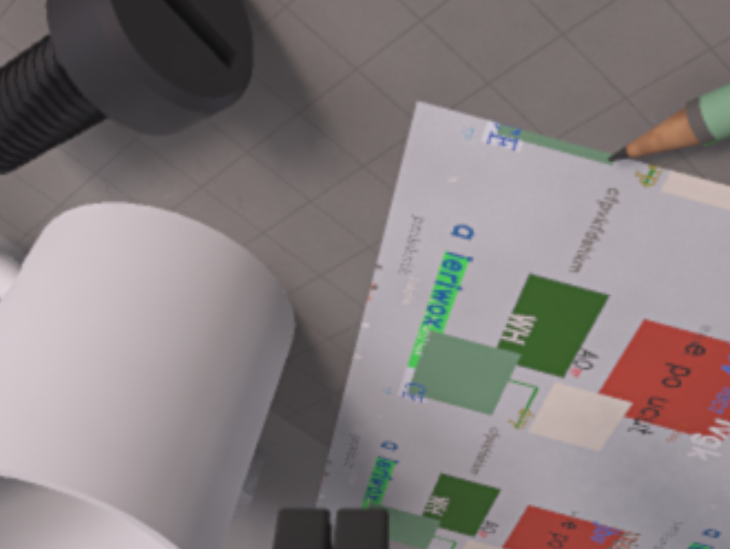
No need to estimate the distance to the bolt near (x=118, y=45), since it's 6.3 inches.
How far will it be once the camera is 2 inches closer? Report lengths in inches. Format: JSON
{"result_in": 4.3}
